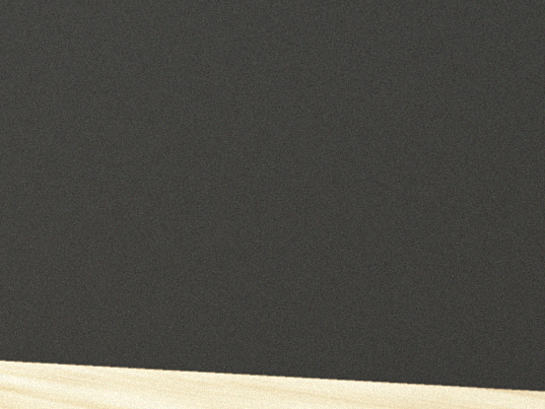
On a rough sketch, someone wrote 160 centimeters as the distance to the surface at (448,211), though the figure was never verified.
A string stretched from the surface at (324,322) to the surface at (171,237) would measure 8 centimeters.
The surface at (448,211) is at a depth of 75 centimeters.
